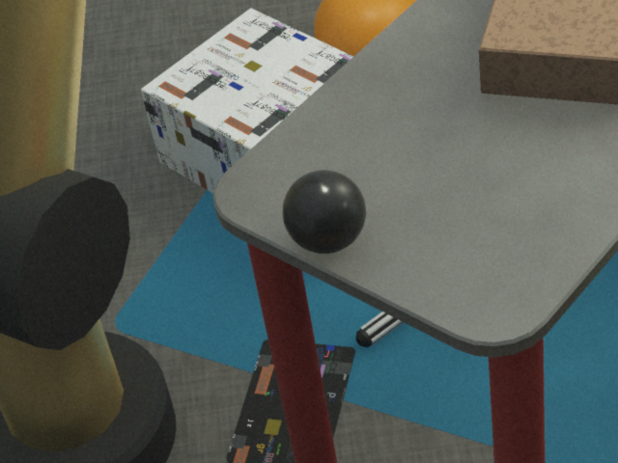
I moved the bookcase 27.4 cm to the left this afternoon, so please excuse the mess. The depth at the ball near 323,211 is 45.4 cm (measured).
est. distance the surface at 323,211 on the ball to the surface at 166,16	50 cm
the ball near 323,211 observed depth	45.4 cm
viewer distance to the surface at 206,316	74.3 cm
